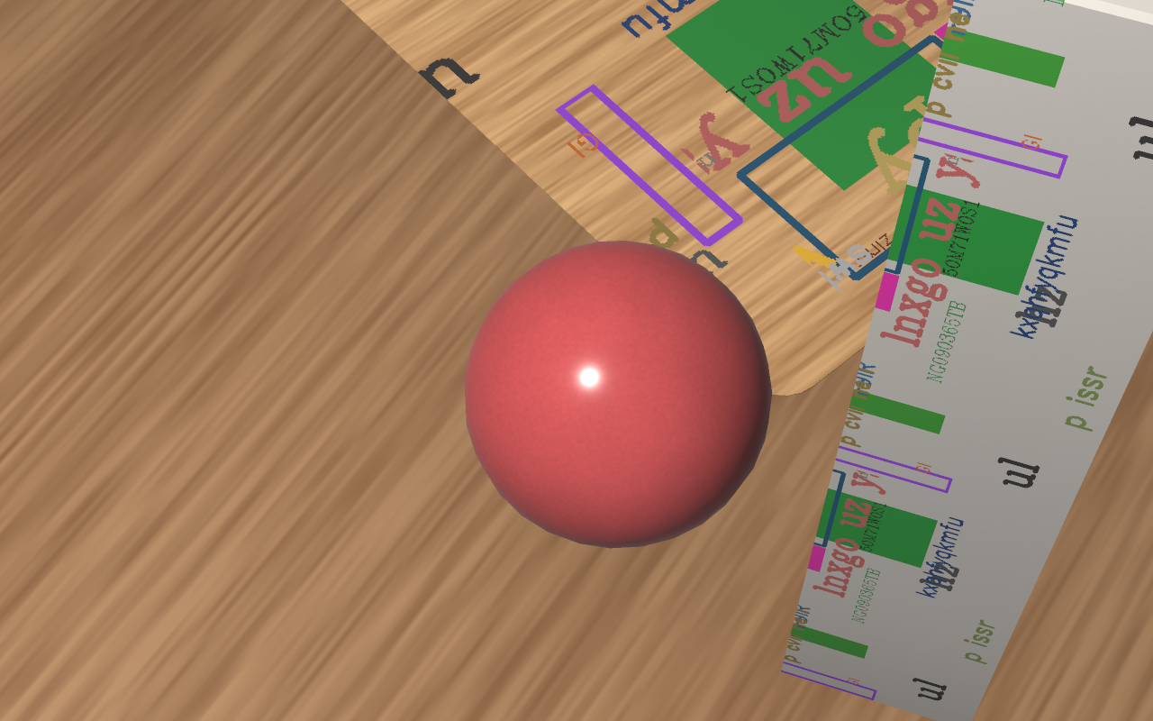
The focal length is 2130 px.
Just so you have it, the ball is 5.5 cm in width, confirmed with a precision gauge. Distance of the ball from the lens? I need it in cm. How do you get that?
Real span: about 5.5 cm (your figure)
Opposite edges: (465, 394), (771, 394)
Apparent span = 771 - 465 = 306 px
Distance from the camera = focal length * real span / apparent span = 2130 * 5.5 / 306 = 38.3 cm
